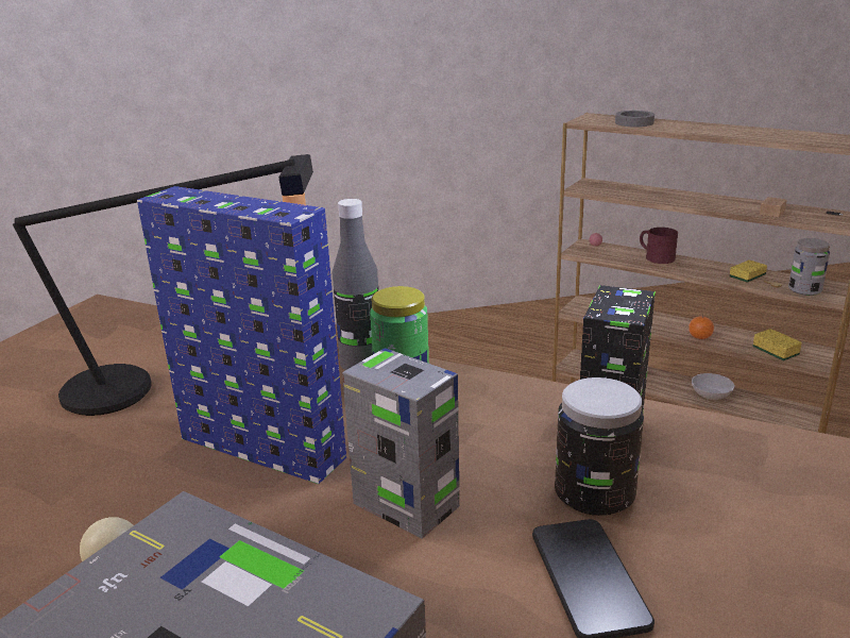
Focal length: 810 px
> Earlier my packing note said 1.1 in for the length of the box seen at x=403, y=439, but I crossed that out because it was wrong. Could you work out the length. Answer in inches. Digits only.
6.9
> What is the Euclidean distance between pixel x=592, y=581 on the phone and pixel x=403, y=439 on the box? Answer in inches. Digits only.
8.3
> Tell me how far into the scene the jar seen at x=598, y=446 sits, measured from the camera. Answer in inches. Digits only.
30.4
